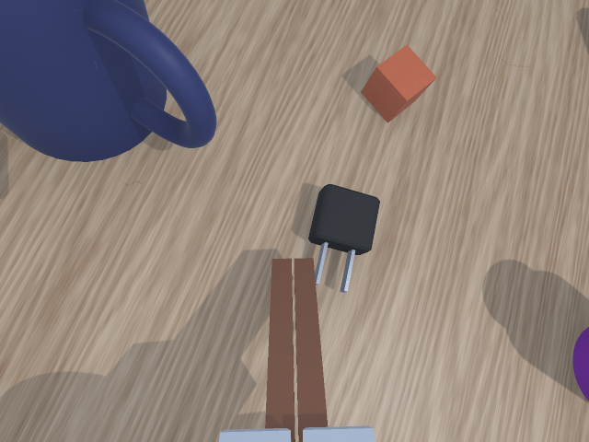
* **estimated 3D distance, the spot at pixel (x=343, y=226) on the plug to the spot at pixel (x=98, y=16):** 11.1 centimetres
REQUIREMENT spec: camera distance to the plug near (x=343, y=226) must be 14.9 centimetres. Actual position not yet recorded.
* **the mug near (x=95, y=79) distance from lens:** 11.8 centimetres
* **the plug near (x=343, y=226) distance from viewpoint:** 15.9 centimetres
